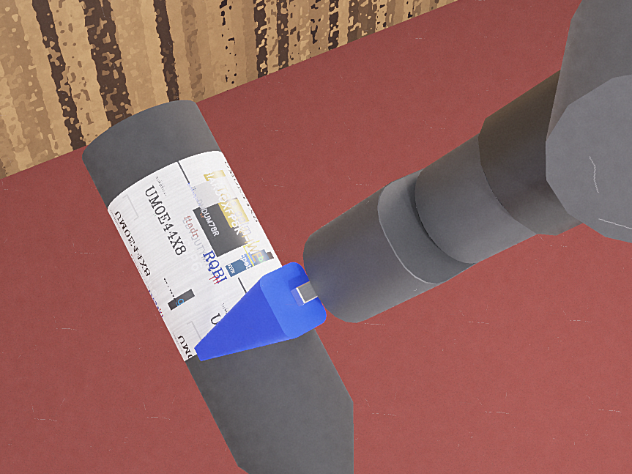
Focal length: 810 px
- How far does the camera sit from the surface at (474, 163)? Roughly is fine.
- about 36 centimeters
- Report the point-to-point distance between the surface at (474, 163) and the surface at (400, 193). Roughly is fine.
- about 4 centimeters
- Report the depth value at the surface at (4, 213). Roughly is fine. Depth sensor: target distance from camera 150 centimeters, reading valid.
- 150 centimeters
